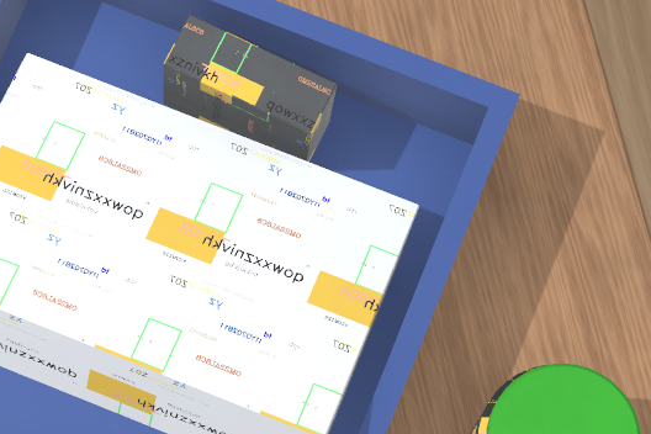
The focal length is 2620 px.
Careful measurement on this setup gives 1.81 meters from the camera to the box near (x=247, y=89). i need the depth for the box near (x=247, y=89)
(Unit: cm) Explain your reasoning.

Distance from the camera = 181.0 cm (your figure)
Answer: 181.0 cm
